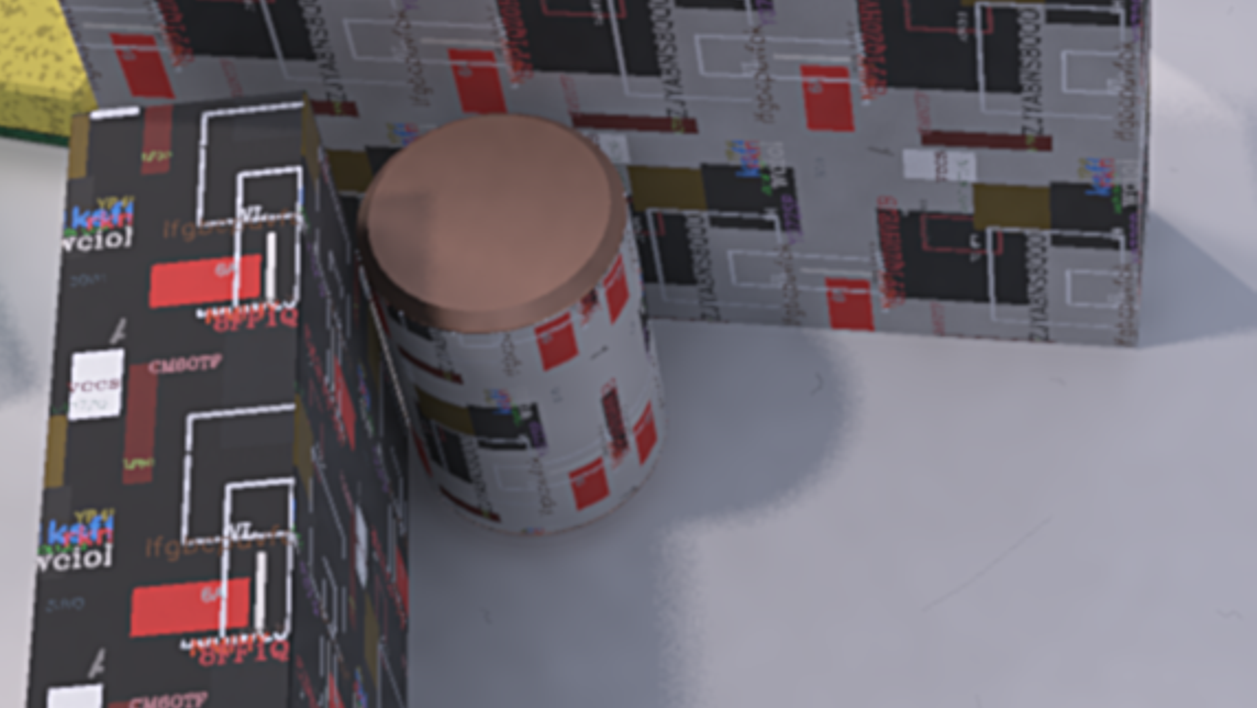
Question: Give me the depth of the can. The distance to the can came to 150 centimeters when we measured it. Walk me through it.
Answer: Distance = 150.0 cm (your figure)
So the depth is 150.0 cm.
